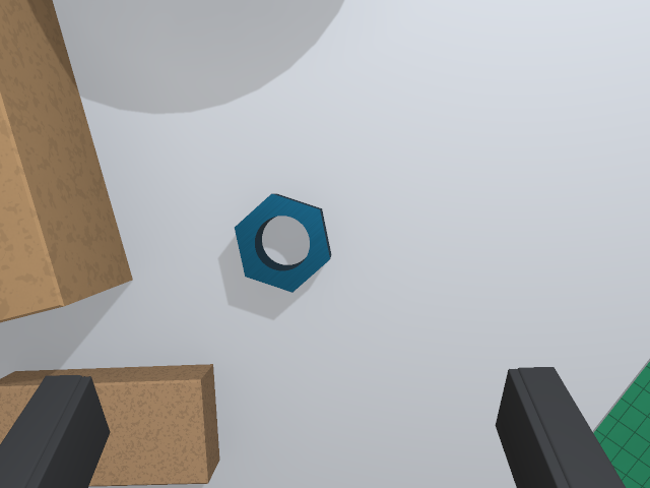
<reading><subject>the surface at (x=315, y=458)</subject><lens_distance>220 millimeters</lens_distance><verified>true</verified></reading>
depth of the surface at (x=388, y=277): 212 millimeters
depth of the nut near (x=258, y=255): 197 millimeters
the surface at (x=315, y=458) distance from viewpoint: 220 millimeters
